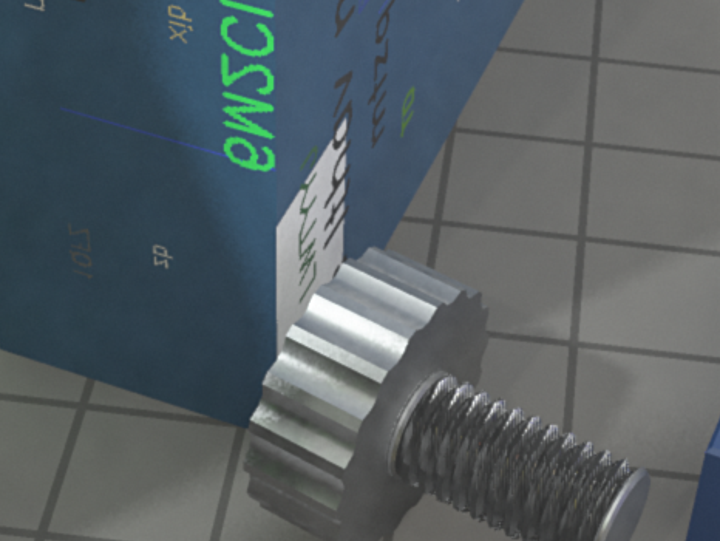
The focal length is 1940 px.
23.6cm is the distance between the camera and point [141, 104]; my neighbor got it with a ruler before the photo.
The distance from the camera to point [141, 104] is 23.6cm.
